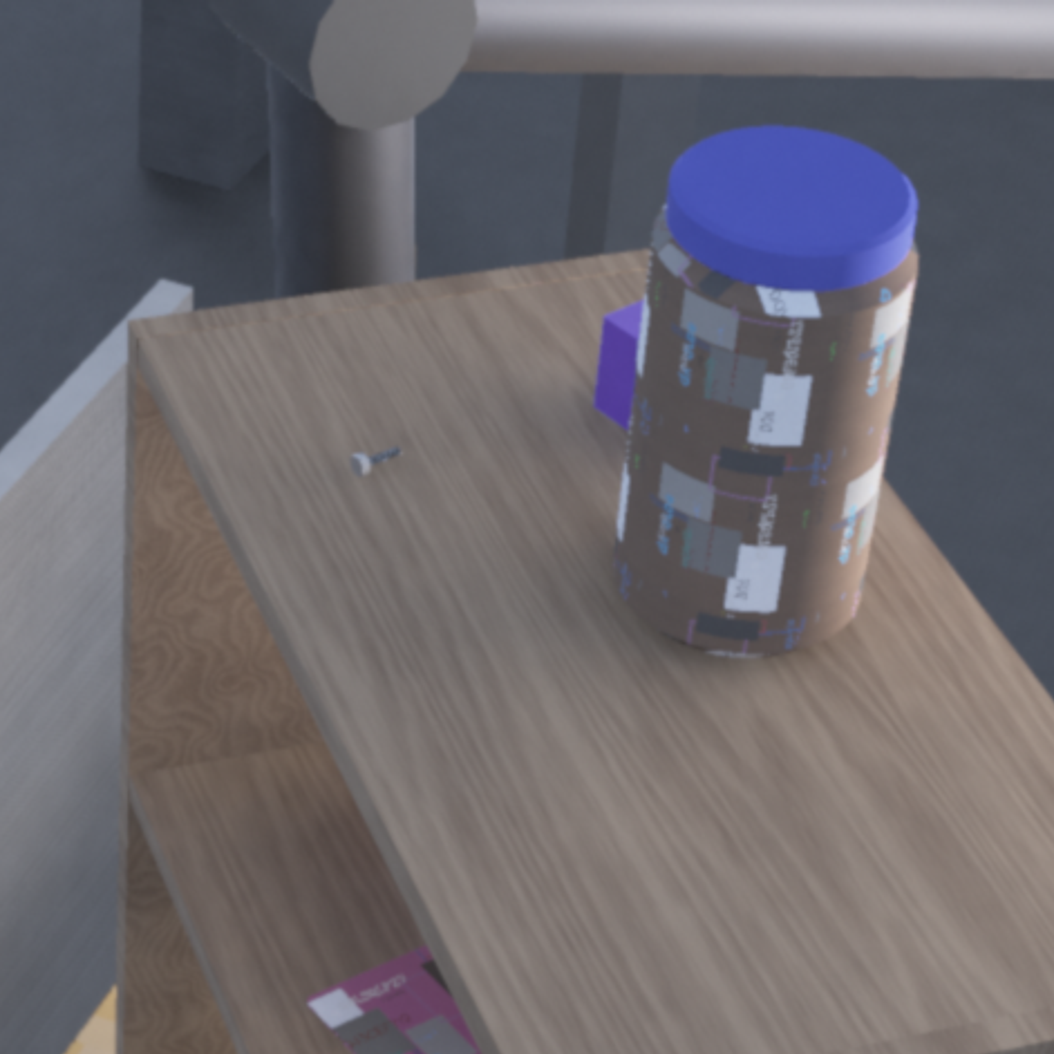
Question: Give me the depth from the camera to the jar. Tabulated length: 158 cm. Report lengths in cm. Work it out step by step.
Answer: 158 cm can't be right, so I'll go by the picture.
Physical size ≈ 15.8 cm
Opposite edges: (726, 655), (801, 130)
Size in the image = sqrt((801 - 726)^2 + (655 - 130)^2) = 530 px
Focal length ≈ 3580 px
Depth = focal length * physical size / size in the image = 3580 * 15.8 / 530 = 106.7 cm
